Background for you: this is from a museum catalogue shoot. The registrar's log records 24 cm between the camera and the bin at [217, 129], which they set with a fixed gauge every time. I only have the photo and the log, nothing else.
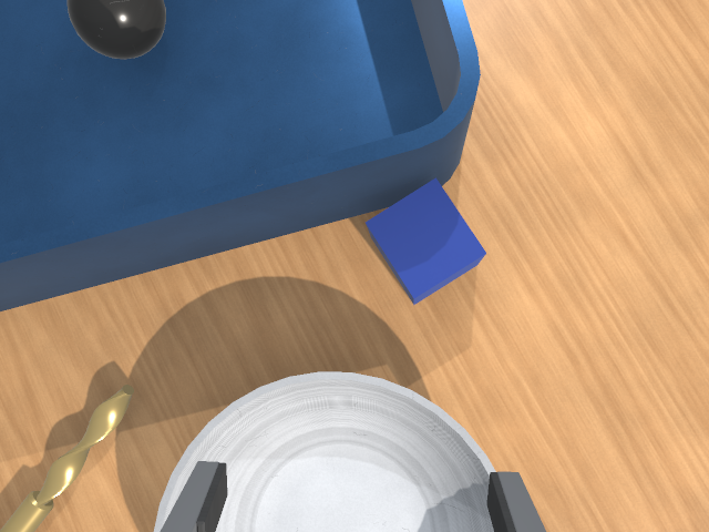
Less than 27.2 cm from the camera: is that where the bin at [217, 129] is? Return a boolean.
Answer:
True
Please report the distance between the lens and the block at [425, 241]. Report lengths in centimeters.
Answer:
The camera is 19.9 cm from the block at [425, 241].
